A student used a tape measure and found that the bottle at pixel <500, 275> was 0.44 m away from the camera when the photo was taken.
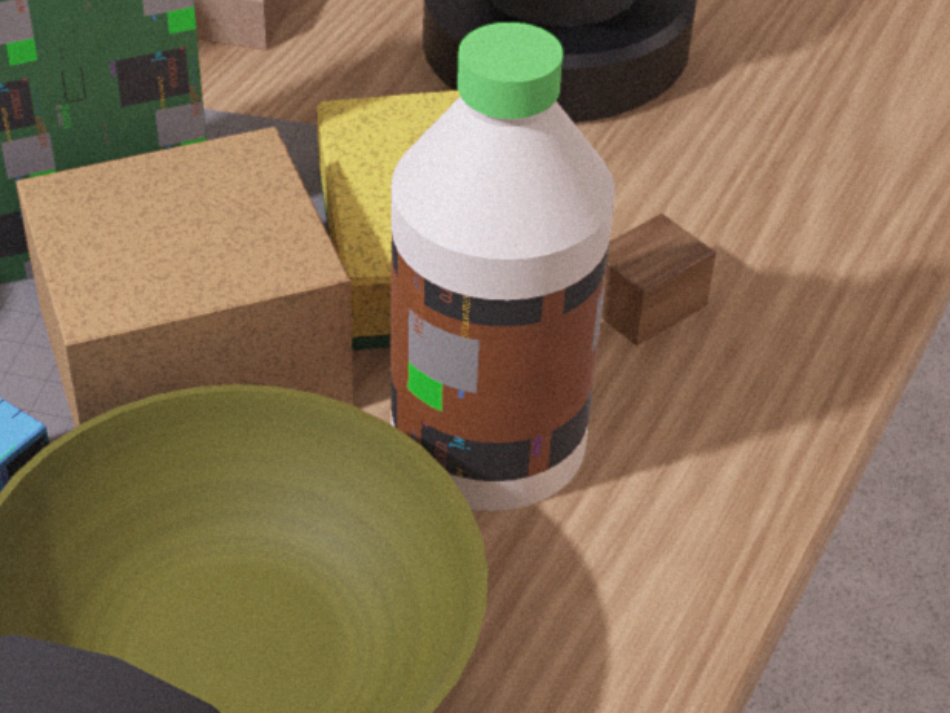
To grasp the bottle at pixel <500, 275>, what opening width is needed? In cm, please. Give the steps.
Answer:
Distance = 44.0 cm (from the question)
Endpoints: (392, 266), (605, 266)
Size in the image = 605 - 392 = 213 px
Focal length ~ 1760 px
Physical size = distance * size in the image / focal length = 44.0 * 213 / 1760 = 5.3 cm
